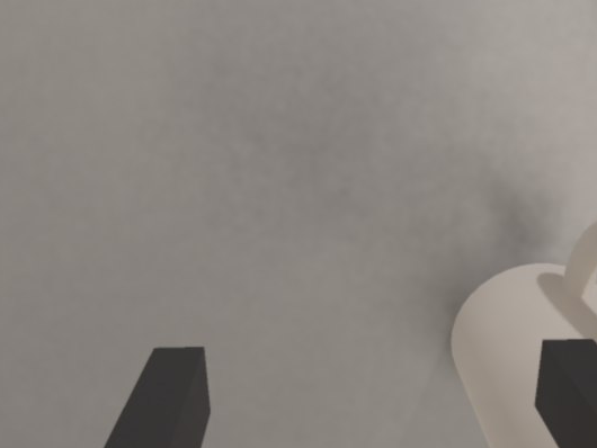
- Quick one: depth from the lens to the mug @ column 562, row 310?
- about 7 inches
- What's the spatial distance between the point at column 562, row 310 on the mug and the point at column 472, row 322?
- about 1.4 inches
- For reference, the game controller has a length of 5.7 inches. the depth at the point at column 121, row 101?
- about 7.6 inches
